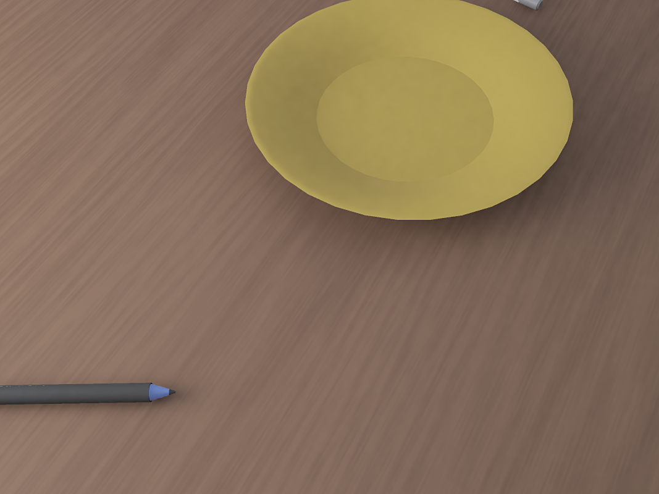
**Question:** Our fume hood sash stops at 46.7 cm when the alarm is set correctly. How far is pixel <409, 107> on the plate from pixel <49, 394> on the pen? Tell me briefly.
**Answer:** Going straight from pixel <409, 107> on the plate to pixel <49, 394> on the pen covers 23.3 cm.

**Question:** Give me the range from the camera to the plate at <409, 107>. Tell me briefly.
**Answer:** The camera is separated from the plate at <409, 107> by 38.4 cm.

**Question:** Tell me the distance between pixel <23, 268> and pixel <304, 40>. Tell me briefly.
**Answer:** Measured point to point, pixel <23, 268> and pixel <304, 40> are 19.9 cm apart.

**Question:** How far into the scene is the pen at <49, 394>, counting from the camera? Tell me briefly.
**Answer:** Seen from the camera, the pen at <49, 394> lies at a depth of 28.7 cm.

